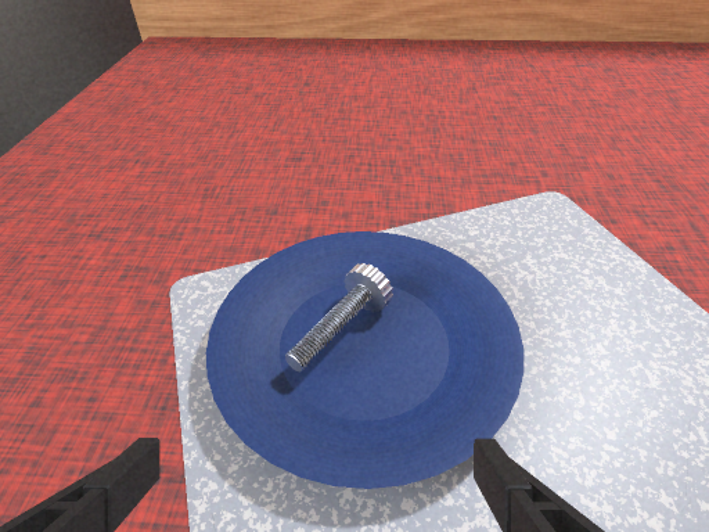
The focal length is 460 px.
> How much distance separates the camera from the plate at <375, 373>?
The camera is 23.9 cm from the plate at <375, 373>.
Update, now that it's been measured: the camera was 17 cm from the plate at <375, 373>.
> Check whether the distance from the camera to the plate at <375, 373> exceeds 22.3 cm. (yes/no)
No.
